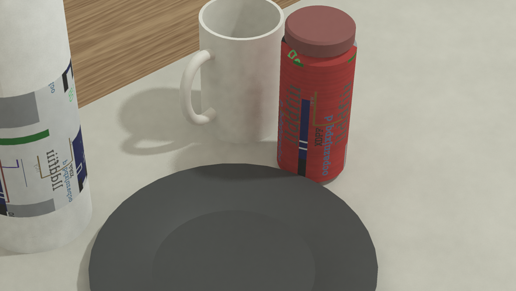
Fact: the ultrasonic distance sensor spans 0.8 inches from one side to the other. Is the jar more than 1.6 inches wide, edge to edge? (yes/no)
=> Yes.
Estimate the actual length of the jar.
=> 5.8 inches.
